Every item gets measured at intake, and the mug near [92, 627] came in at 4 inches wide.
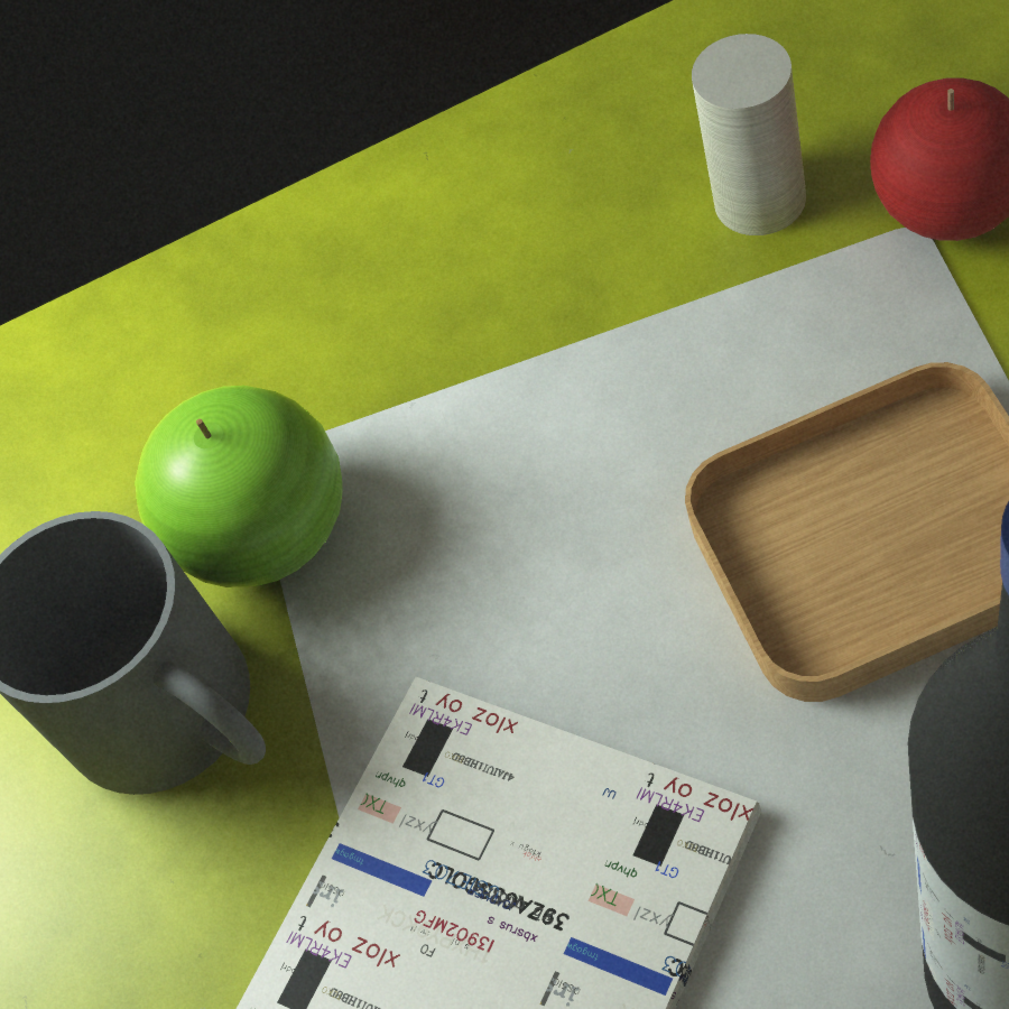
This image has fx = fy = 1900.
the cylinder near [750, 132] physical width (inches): 2
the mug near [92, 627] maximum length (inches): 6
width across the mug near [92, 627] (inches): 4
